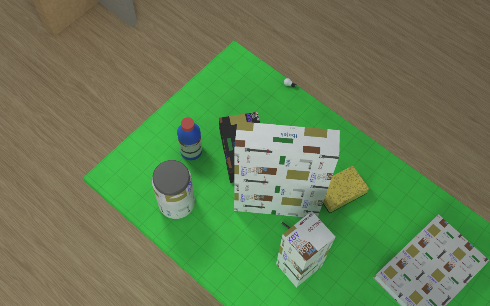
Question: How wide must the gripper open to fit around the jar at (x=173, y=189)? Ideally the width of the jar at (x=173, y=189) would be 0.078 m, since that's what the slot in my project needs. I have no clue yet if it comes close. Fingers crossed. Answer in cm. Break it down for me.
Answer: Distance ≈ 127.2 cm
Endpoints: (155, 194), (192, 184)
Size in pixels = √((192 - 155)² + (194 - 184)²) = 38 px
Focal length ≈ 600 px
Physical size = distance · size in pixels / focal length = 127.2 · 38 / 600 = 8.1 cm
